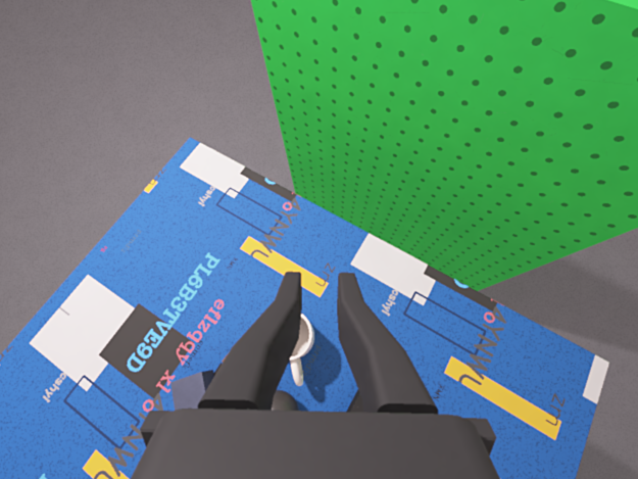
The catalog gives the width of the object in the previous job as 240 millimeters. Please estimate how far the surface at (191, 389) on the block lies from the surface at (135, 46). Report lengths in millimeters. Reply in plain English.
Looks like 2443 millimeters.
